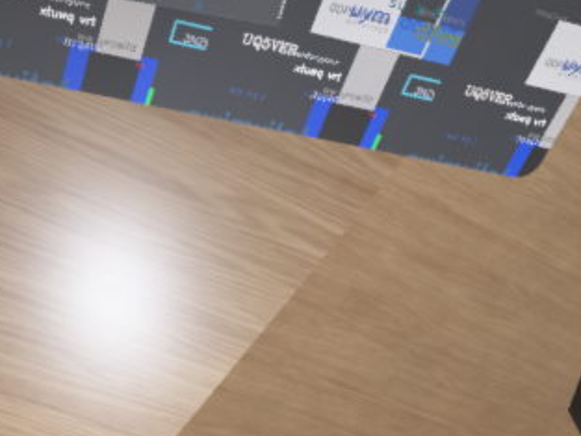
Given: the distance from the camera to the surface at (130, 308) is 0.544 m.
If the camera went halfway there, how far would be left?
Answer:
0.272 m
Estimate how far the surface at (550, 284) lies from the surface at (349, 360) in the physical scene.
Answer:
0.427 m
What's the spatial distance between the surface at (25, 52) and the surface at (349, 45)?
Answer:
0.186 m
